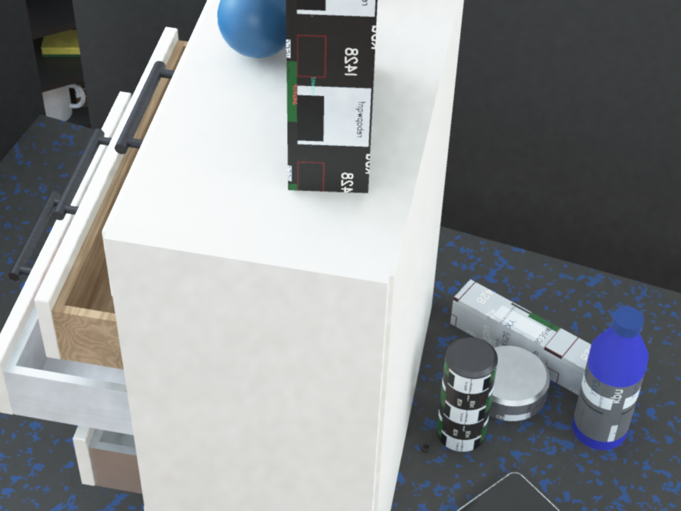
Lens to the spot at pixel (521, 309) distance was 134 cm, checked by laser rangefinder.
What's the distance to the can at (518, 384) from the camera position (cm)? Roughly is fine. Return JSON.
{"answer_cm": 129}
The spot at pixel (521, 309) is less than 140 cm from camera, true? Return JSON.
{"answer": true}
